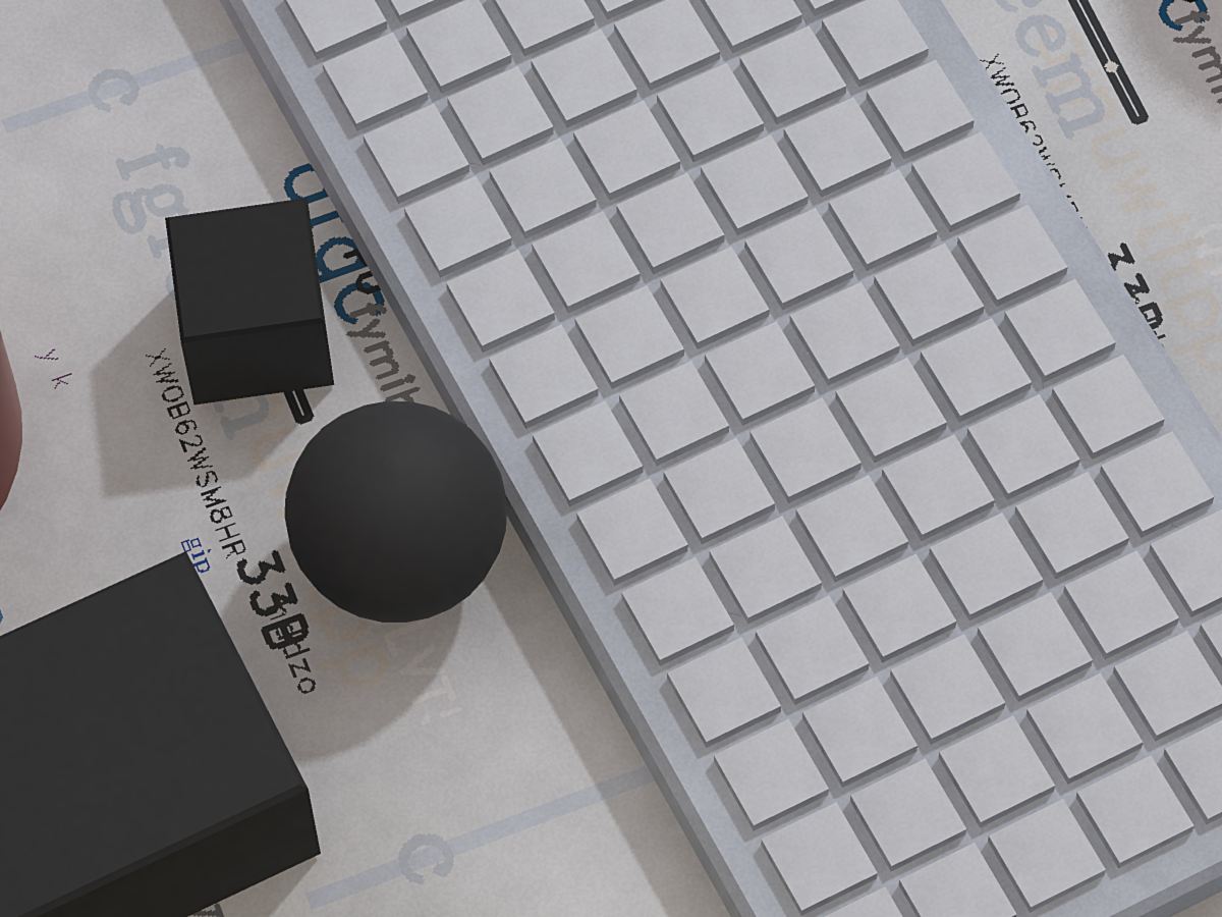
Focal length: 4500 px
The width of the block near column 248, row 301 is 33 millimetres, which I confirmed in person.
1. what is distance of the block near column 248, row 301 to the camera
1030 millimetres
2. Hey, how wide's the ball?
50 millimetres
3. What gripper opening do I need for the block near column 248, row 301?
33 millimetres
